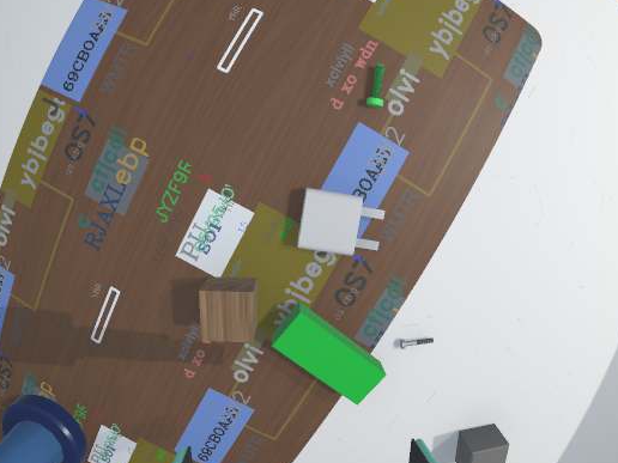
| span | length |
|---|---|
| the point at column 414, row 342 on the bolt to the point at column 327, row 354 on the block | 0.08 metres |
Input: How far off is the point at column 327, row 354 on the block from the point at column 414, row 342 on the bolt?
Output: It comes to 0.08 metres.
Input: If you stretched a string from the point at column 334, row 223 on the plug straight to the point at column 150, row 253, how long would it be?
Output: Straight line: 0.151 metres.
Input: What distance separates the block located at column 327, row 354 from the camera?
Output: The depth is 0.318 metres.
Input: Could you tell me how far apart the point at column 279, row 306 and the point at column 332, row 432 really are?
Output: It comes to 0.136 metres.
